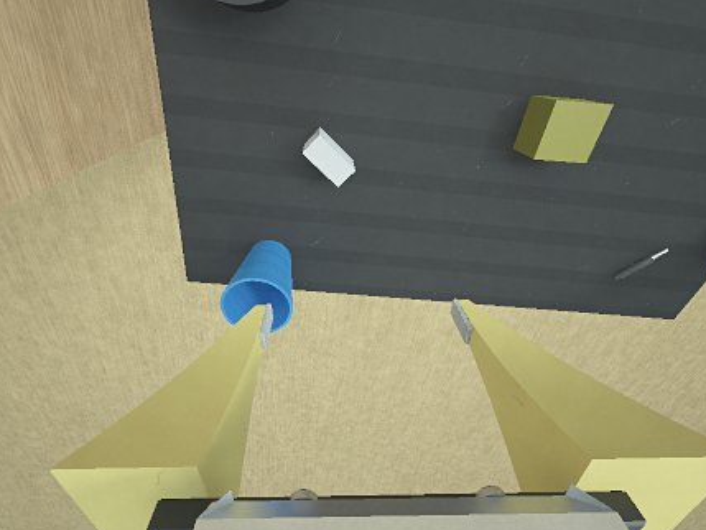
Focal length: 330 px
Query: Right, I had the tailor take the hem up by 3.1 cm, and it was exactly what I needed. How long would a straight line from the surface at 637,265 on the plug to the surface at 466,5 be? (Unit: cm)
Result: About 35.5 centimeters.
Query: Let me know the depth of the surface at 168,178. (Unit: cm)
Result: About 122.3 centimeters.
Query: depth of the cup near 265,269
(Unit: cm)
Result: About 30.9 centimeters.
